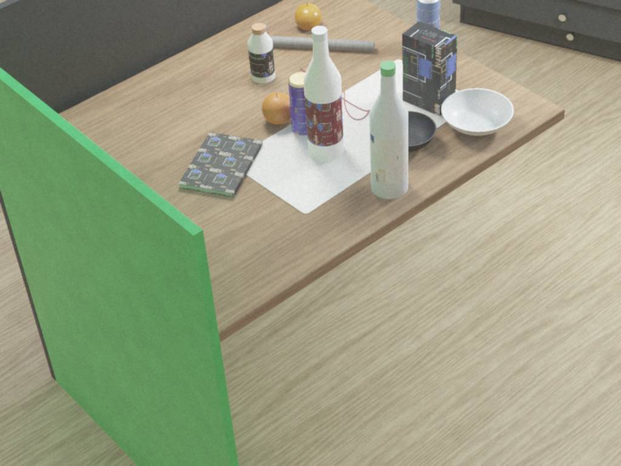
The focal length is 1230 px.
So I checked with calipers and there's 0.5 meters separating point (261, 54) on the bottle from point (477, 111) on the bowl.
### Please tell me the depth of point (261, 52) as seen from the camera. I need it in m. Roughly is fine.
2.8 meters

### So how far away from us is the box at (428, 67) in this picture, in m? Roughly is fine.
2.6 meters

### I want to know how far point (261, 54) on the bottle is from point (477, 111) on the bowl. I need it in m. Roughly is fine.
0.5 meters

